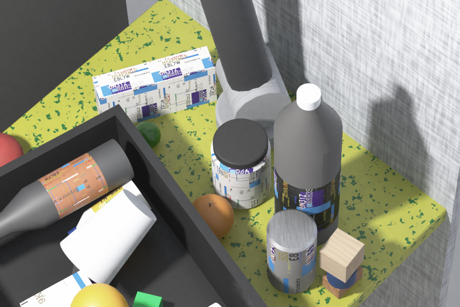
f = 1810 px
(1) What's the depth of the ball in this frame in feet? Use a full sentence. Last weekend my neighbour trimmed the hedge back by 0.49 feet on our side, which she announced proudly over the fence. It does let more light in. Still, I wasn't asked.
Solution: Relative to the camera, the ball sits at a depth of 8.3 feet.
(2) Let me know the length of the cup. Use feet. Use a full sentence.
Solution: The overall length of the cup works out to 0.4 feet.
